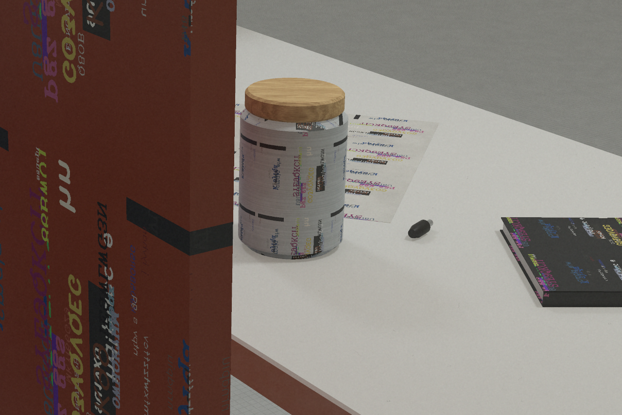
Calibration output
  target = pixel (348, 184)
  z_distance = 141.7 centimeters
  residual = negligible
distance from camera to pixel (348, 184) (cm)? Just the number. 141.7
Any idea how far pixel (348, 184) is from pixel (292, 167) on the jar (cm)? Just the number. 23.4
